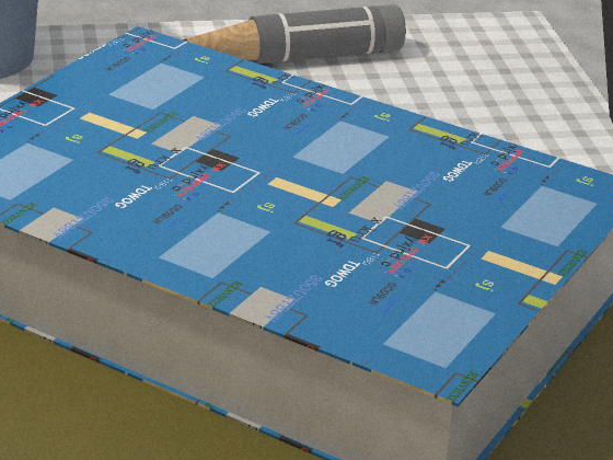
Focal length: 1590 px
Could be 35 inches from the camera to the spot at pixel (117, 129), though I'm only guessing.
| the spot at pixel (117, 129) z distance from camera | 20 inches |
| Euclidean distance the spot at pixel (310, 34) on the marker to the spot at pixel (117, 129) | 6 inches |
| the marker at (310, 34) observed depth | 25 inches |
